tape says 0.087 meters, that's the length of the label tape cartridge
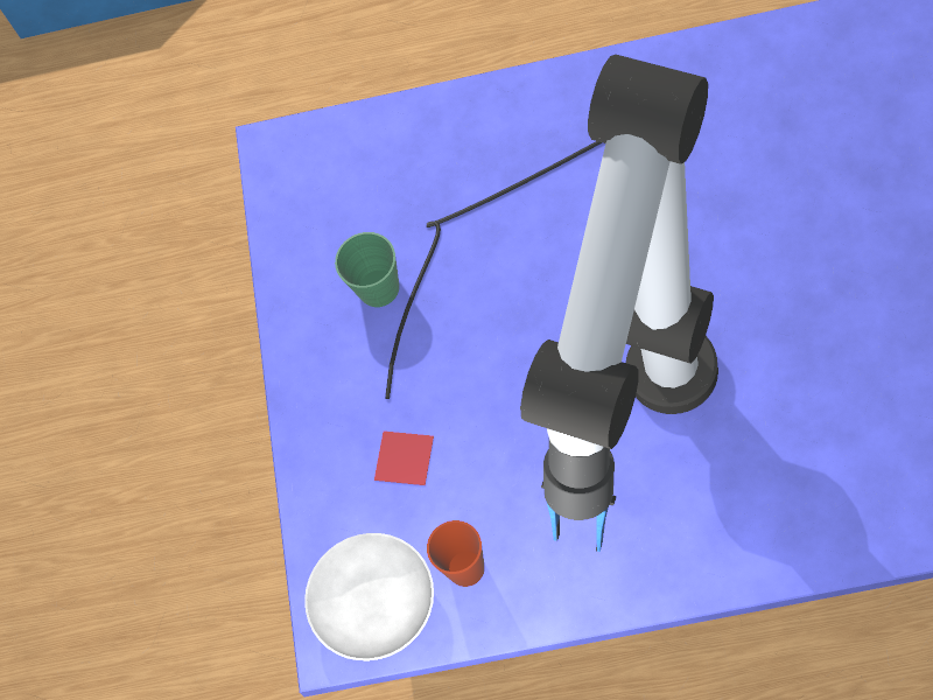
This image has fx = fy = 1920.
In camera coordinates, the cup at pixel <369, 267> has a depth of 2.71 meters.
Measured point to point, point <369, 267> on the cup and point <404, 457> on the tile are 0.29 meters apart.
